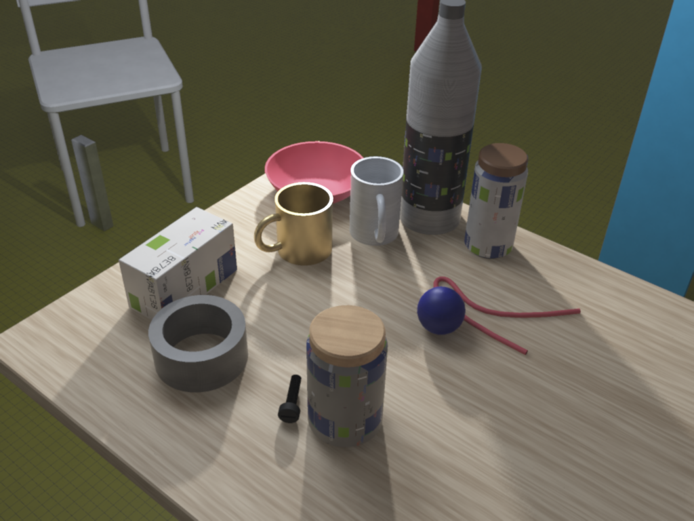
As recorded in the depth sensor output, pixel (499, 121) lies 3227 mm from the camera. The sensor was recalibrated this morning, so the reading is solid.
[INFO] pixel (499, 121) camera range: 3227 mm
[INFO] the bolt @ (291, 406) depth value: 787 mm
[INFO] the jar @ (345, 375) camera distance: 701 mm
